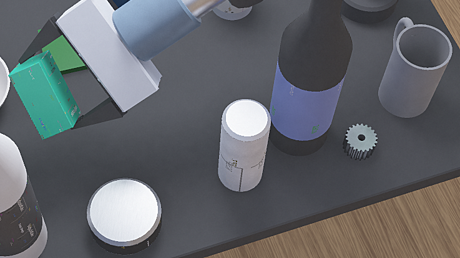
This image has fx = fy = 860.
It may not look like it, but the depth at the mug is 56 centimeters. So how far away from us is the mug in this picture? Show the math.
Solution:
Distance = 56.0 cm (from the question)
There's nothing to calculate: the depth is 56.0 cm.
